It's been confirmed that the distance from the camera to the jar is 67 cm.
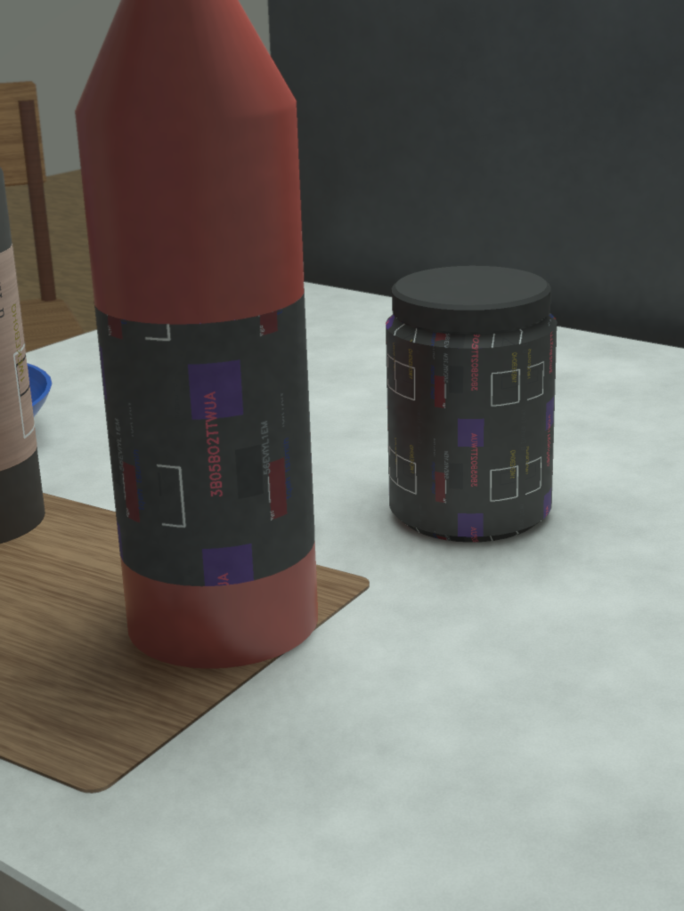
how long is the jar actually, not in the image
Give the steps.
Depth = 67.0 cm (from the question)
Edges: (471, 266), (471, 542)
Size in pixels = 542 - 266 = 276 px
Focal length: about 1370 px
Actual size = depth * size in pixels / focal length = 67.0 * 276 / 1370 = 13.5 cm
